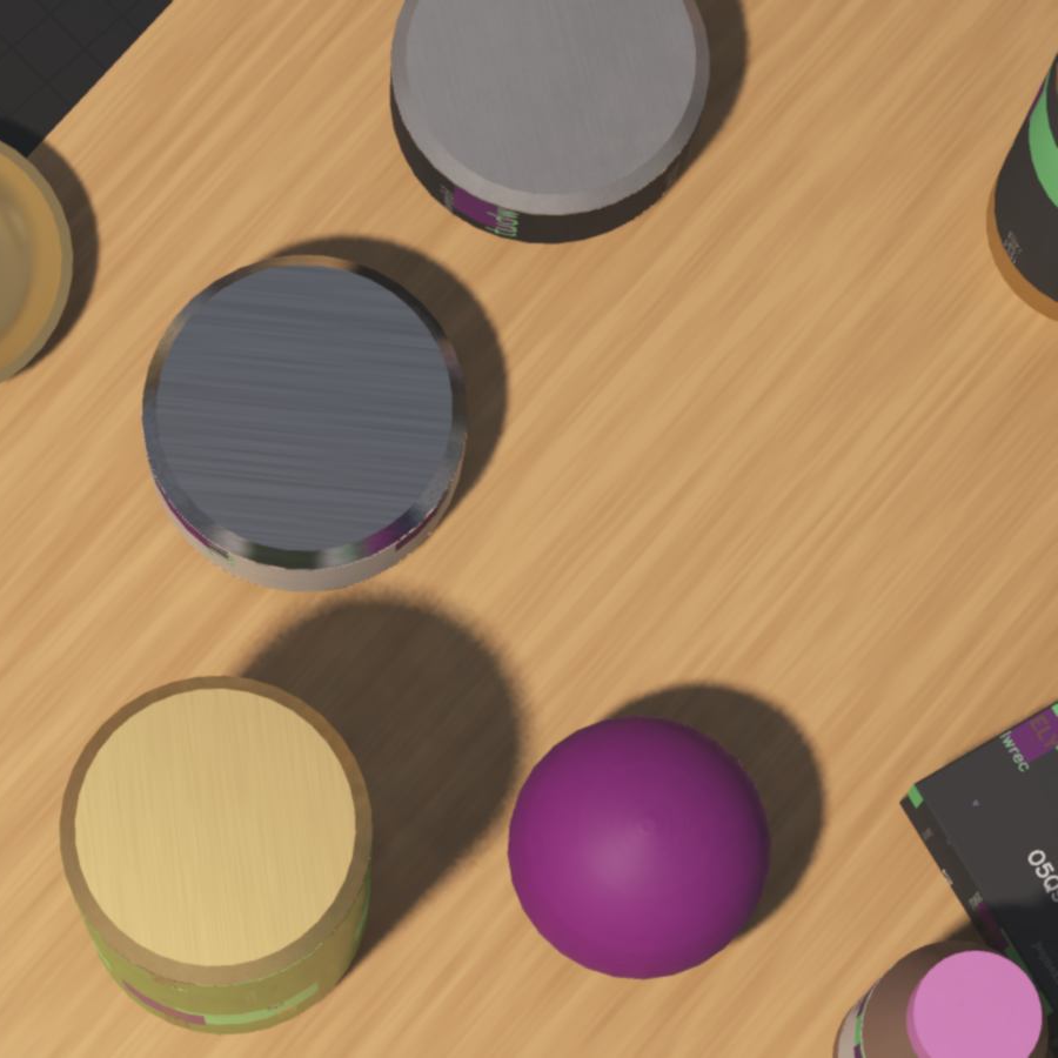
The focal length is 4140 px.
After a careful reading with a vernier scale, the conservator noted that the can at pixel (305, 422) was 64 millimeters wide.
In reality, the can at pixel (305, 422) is 64 millimeters wide.
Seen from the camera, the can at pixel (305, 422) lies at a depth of 818 millimeters.
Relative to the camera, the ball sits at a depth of 775 millimeters.
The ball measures 50 millimeters across.
